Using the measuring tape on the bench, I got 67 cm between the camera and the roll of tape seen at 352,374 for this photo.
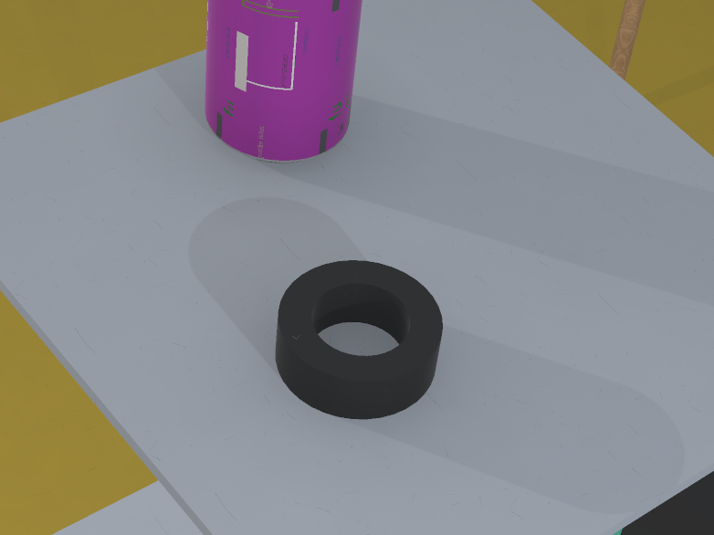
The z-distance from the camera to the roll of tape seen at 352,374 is 67 cm.
